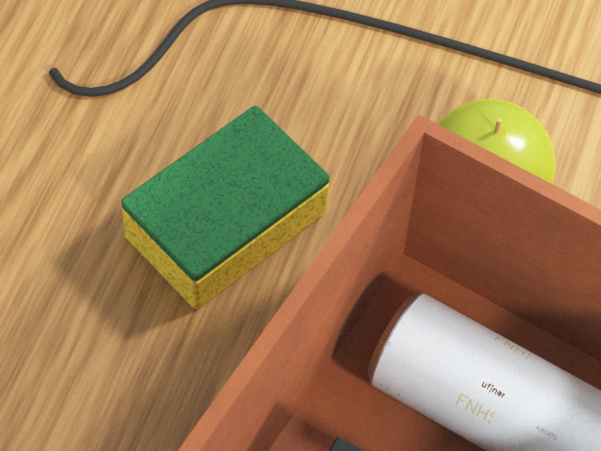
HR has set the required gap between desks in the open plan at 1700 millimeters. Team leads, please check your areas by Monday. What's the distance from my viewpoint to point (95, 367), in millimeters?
906 millimeters

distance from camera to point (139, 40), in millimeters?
1011 millimeters

